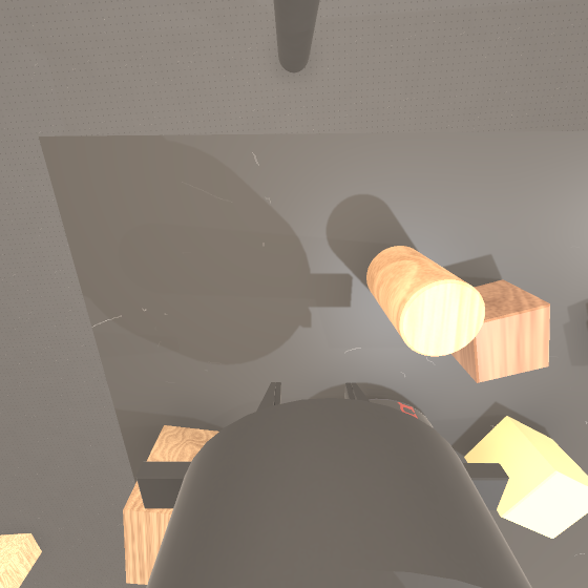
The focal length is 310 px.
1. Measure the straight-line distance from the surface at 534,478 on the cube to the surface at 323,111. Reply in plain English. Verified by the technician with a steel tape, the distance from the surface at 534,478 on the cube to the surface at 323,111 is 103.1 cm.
I get 103.1 cm.
